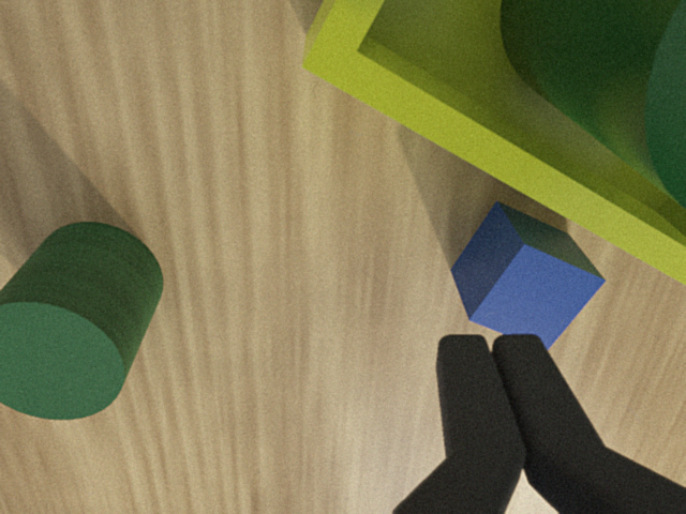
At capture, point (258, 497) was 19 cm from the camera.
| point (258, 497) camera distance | 19 cm |
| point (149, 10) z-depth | 11.3 cm |
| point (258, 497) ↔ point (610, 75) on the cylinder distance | 16.9 cm |
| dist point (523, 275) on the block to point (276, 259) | 6 cm |
